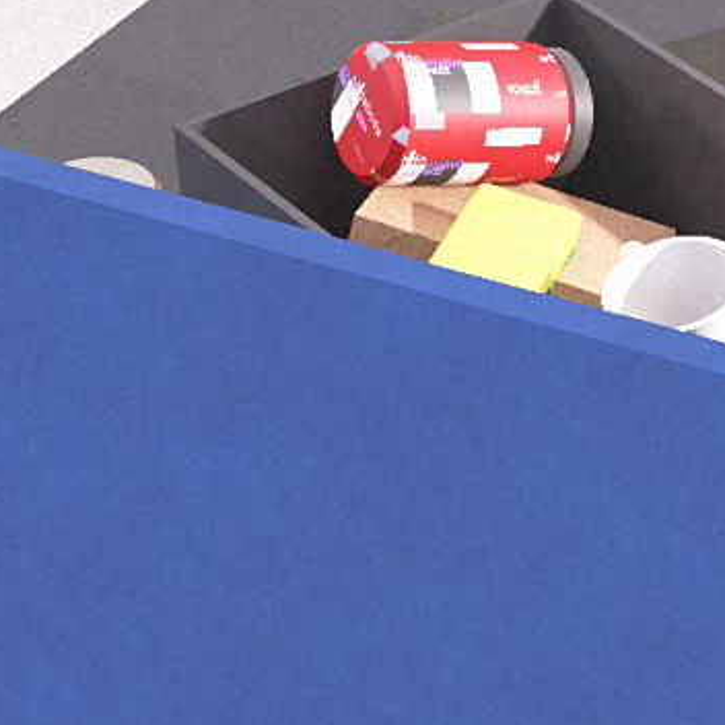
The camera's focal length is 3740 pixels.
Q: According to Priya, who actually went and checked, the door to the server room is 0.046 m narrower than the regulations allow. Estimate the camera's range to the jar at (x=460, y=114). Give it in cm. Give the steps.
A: True size ≈ 7.6 cm
Edge pixels: (462, 44), (462, 182)
Apparent size = 182 − 44 = 138 px
Depth = focal length × true size / apparent size = 3740 × 7.6 / 138 = 206.0 cm
